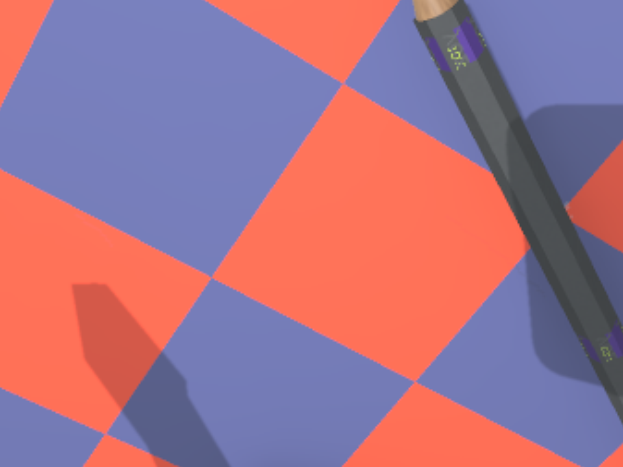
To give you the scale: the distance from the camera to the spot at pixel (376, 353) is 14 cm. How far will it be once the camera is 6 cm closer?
8 cm

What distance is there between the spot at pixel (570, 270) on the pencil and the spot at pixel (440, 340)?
2.6 cm

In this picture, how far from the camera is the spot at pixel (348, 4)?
11.1 cm

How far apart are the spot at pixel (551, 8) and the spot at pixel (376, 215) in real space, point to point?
3.9 cm

